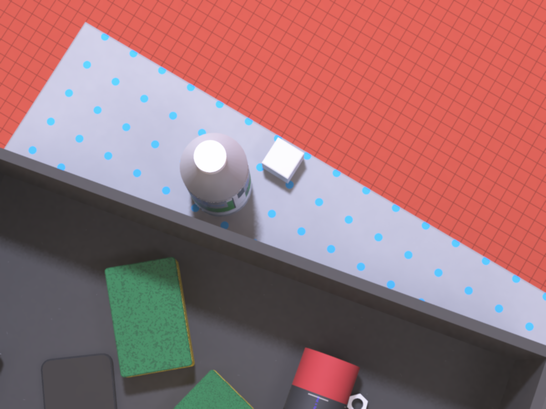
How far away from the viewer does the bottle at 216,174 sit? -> 118cm
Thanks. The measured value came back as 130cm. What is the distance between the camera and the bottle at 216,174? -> 130cm
